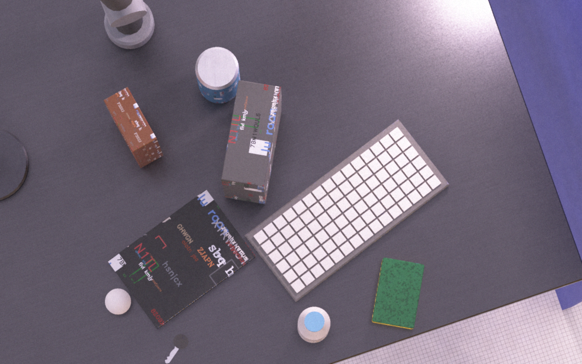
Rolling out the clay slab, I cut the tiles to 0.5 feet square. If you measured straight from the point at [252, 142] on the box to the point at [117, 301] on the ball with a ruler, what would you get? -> 1.1 feet.
